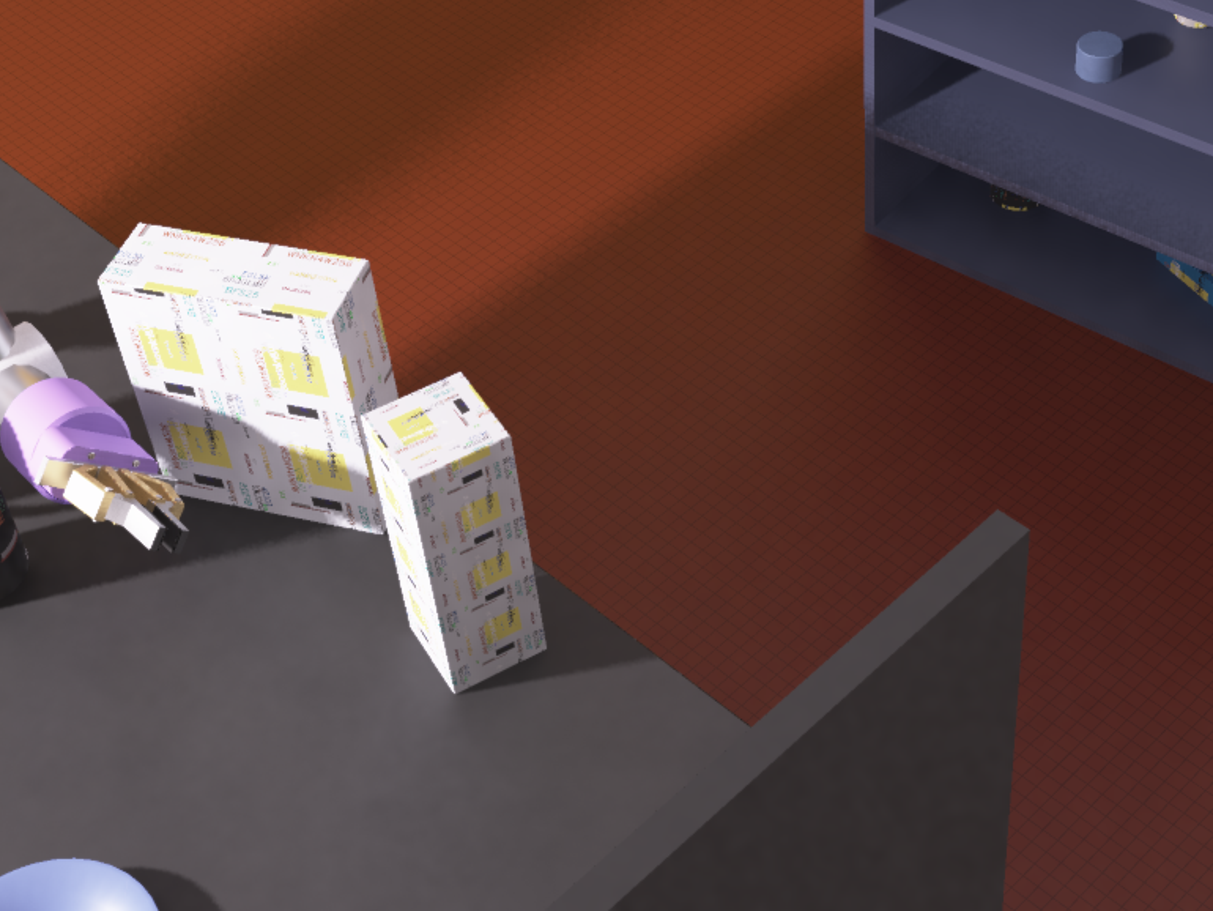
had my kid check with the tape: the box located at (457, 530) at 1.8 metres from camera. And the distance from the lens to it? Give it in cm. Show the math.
Depth ≈ 180.0 cm (given)
Answer: 180.0 cm
